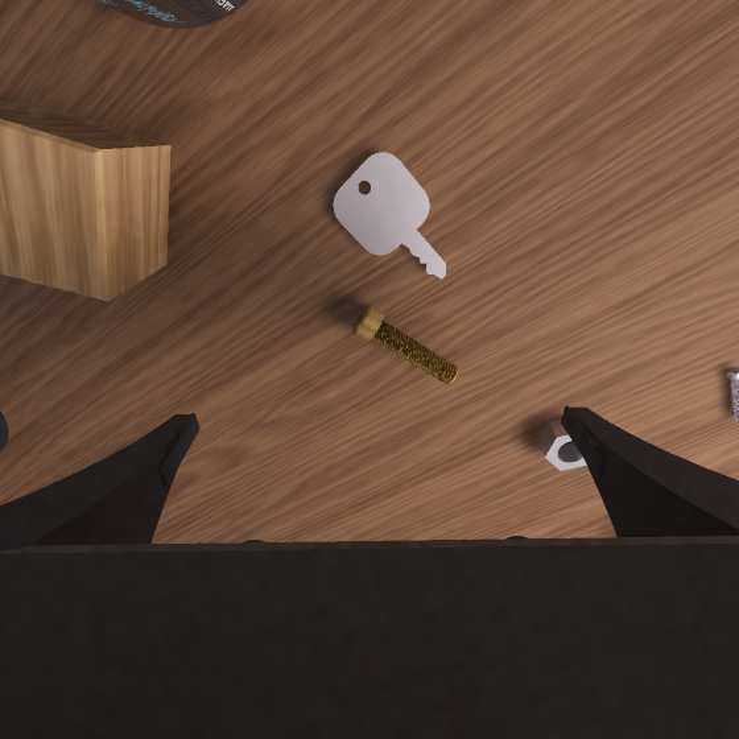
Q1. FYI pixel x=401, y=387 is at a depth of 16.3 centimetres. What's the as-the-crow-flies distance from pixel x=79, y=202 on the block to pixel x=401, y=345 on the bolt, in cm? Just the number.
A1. 9.8

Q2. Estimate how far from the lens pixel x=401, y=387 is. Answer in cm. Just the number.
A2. 16.3

